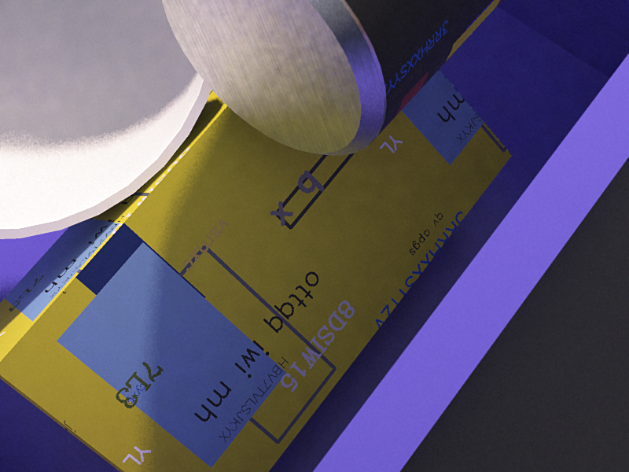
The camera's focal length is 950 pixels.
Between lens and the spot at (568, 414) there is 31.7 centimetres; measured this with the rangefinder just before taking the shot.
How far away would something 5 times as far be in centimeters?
158.5 centimetres.
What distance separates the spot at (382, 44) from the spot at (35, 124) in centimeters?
13.2 centimetres.
